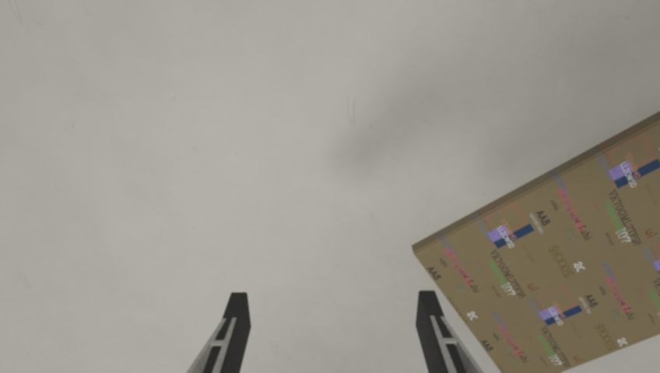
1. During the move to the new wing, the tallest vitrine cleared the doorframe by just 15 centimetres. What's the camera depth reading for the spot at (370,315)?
about 30 centimetres
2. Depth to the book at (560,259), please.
about 25.9 centimetres
